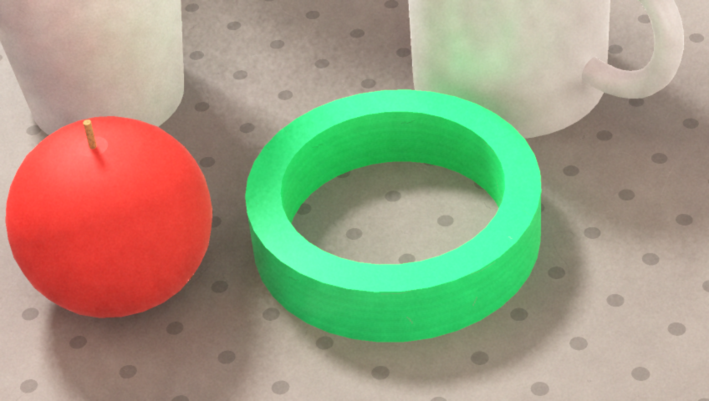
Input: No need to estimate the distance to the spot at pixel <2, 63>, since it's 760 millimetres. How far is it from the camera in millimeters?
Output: 760
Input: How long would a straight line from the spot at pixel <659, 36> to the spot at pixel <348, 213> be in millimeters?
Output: 144
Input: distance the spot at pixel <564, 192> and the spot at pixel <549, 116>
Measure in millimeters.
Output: 38
